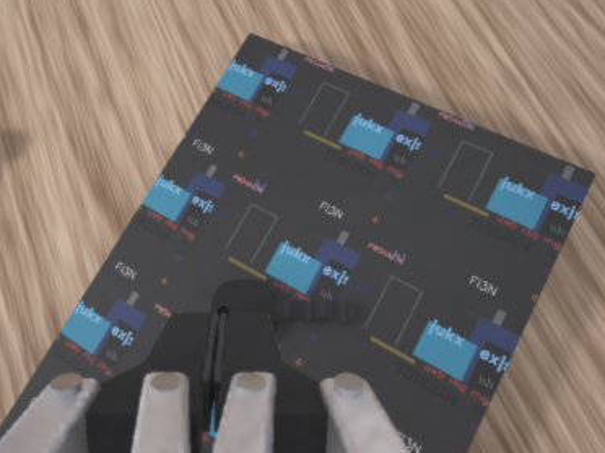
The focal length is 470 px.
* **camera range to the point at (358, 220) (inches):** 7
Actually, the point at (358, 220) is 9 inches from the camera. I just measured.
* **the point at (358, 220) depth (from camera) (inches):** 9
